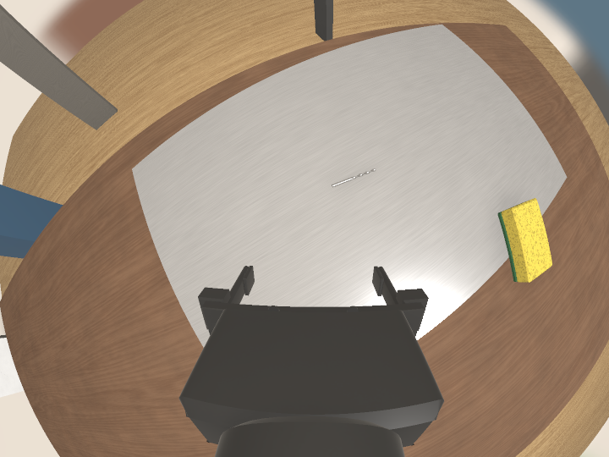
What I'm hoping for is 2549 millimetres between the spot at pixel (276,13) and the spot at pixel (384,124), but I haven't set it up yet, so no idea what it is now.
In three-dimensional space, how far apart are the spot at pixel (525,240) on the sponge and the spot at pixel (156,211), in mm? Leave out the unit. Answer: 431
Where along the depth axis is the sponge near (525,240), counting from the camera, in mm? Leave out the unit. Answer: 181
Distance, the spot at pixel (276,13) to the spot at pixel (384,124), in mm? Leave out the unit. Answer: 2007
